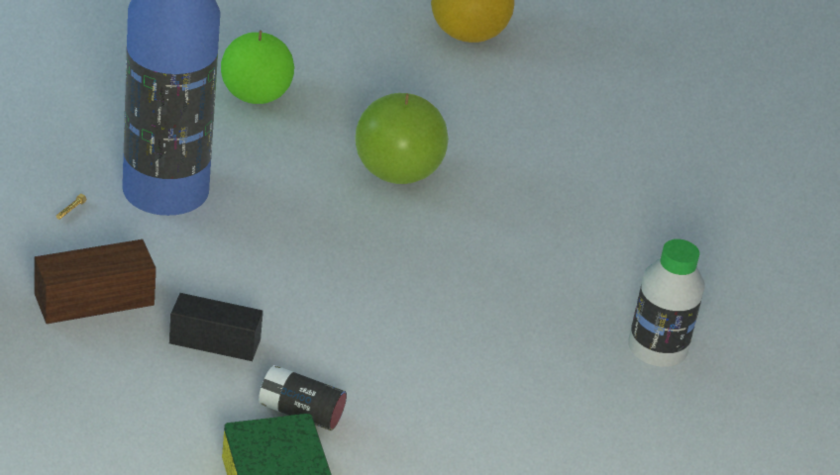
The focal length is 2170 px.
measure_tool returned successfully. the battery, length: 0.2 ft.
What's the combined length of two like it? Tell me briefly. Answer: It works out to 0.4 ft.
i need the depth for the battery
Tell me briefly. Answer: That's 5.1 ft.
